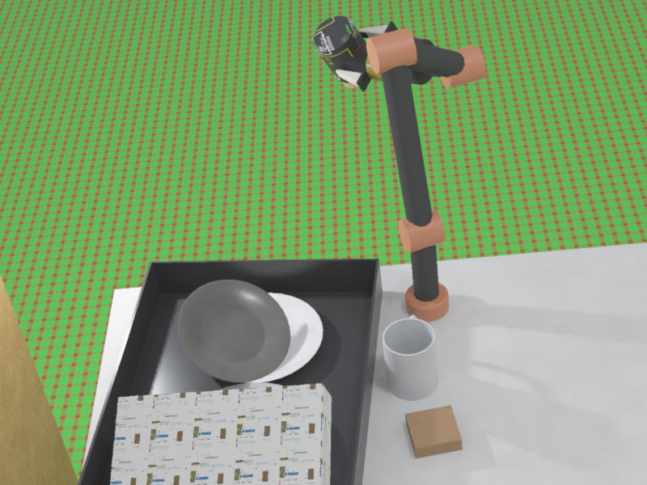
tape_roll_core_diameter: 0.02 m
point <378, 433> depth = 1.87 m
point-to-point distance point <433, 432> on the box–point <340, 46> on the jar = 0.65 m
